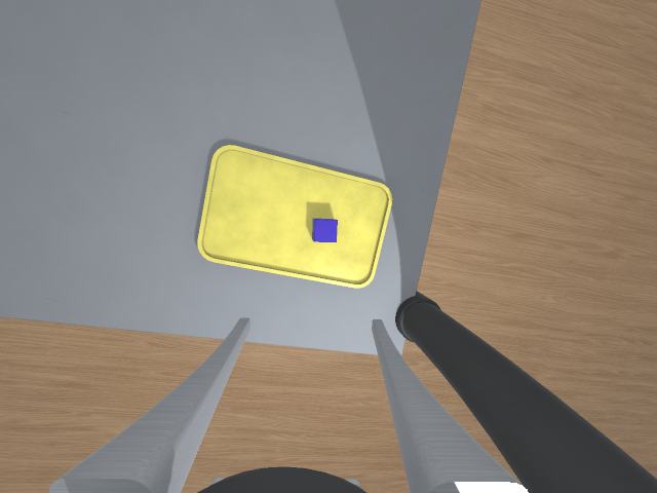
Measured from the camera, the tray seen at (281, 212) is 47.5 cm away.
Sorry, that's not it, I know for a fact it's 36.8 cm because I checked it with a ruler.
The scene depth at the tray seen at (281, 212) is 36.8 cm.
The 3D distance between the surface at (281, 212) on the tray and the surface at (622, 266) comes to 146.8 cm.
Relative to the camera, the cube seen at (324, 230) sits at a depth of 35 cm.
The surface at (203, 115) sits 34.1 cm from the camera.
